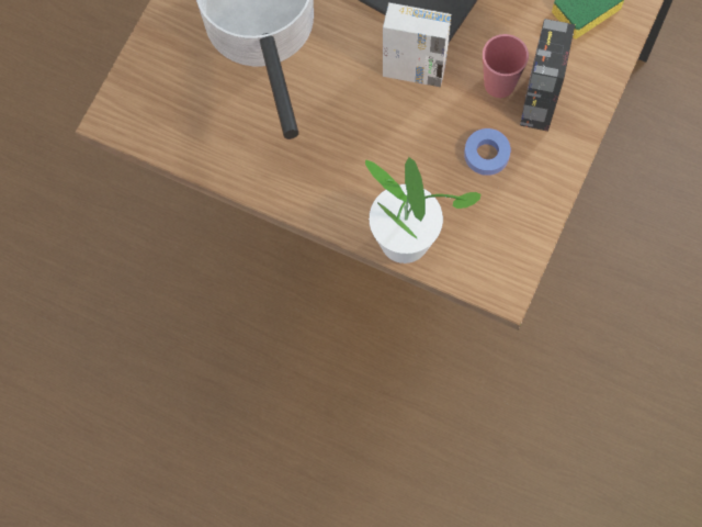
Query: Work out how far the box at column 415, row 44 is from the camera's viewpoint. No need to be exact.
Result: 1.9m
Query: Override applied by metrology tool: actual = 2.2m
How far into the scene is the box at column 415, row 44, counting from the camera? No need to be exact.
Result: 2.2m
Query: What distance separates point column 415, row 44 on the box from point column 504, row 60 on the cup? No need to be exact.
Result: 0.2m
